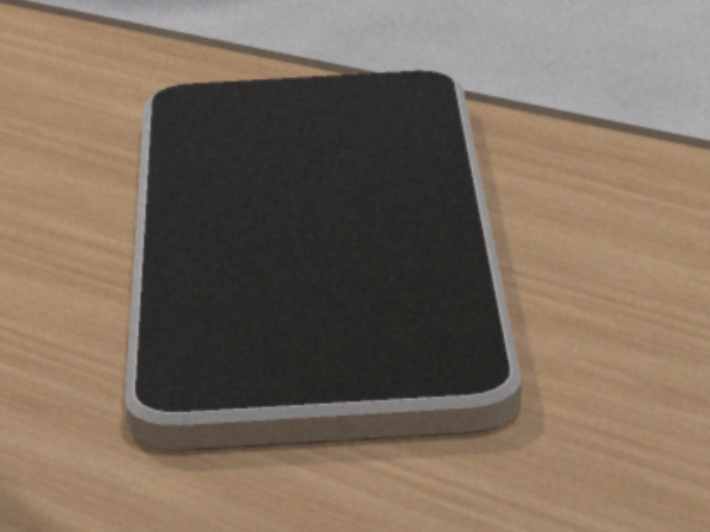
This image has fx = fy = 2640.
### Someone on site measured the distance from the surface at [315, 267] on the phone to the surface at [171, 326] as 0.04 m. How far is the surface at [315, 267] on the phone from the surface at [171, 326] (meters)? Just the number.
0.04

